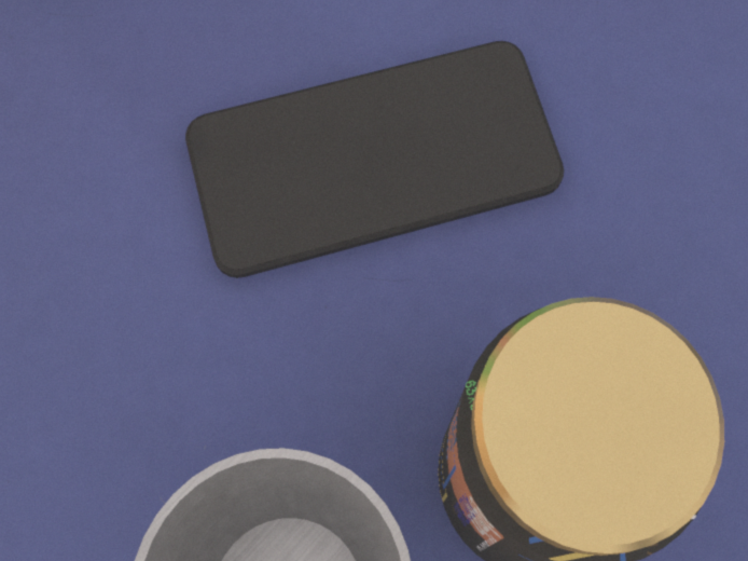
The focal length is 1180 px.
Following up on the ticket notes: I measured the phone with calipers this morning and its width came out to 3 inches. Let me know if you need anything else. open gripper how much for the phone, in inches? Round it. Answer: 3 inches.
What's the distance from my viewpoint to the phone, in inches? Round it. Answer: 21 inches.
